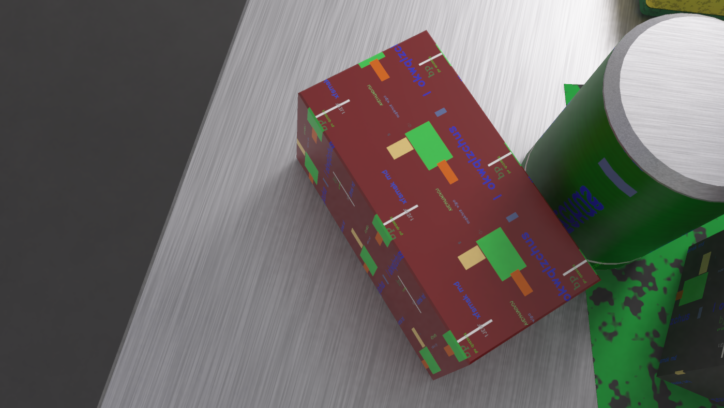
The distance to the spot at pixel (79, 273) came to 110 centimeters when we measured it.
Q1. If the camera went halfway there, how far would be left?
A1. 55 centimeters.

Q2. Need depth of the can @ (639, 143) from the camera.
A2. 24.3 centimeters.

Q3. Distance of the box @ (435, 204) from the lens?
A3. 27.4 centimeters.

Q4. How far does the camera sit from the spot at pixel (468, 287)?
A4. 26.4 centimeters.

